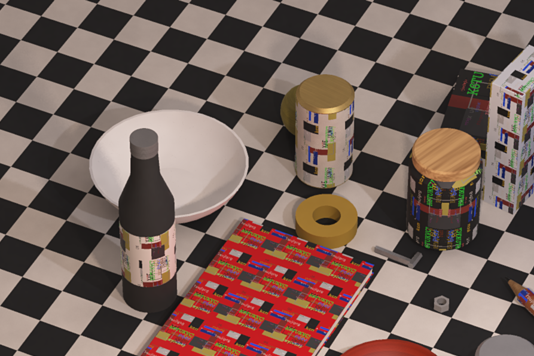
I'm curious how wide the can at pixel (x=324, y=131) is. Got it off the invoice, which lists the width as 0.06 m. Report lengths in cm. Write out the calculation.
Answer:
Physical size: about 6.0 cm (given)
So the width is 6.0 cm.
